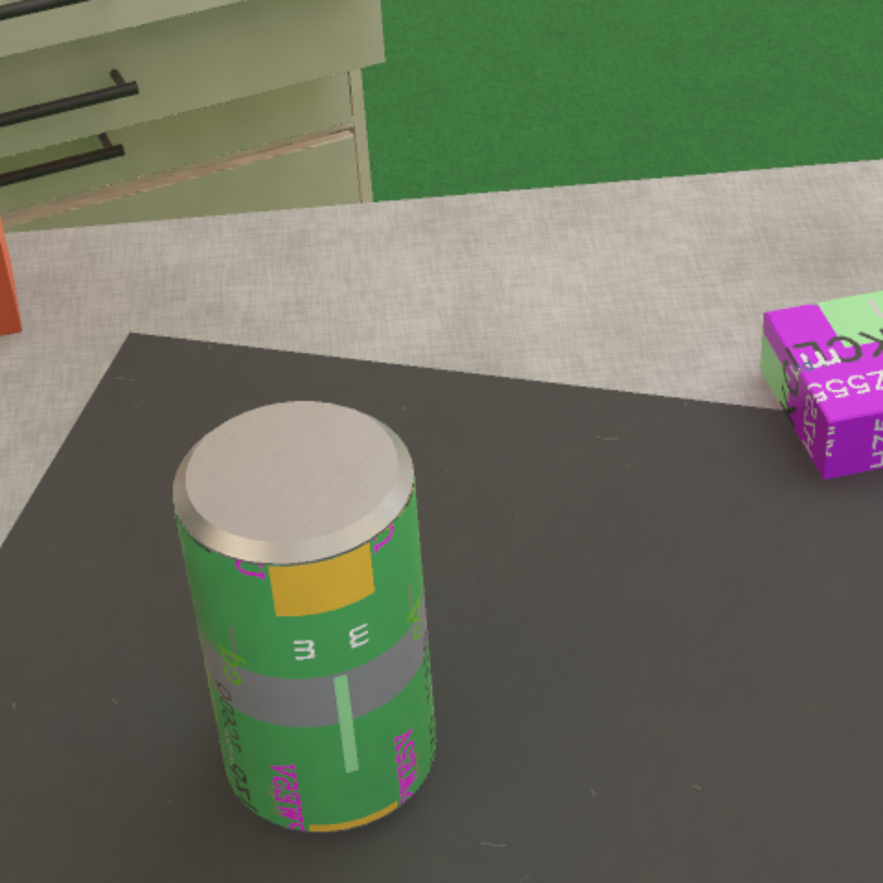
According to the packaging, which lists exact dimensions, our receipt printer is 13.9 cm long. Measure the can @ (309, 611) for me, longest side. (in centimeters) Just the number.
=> 13.2
